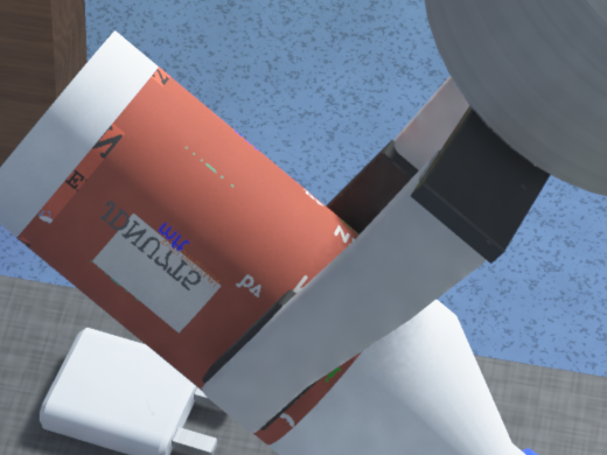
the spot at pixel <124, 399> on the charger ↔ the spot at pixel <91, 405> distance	12 mm
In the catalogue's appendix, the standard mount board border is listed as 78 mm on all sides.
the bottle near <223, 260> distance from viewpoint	691 mm
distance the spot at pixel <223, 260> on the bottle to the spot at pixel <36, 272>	1447 mm
